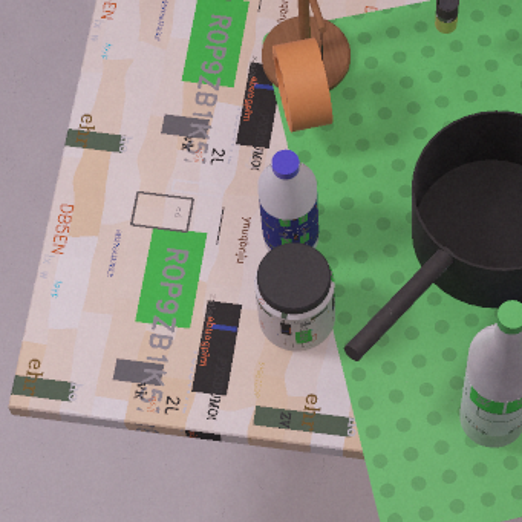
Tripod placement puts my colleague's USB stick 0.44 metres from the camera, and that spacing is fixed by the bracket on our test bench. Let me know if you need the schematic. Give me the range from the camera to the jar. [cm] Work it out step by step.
Real size ~ 8.6 cm
Edge pixels: (256, 296), (334, 296)
Size in the image = 334 - 256 = 78 px
Focal length ~ 1910 px
Distance from the camera = focal length * real size / size in the image = 1910 * 8.6 / 78 = 210.6 cm
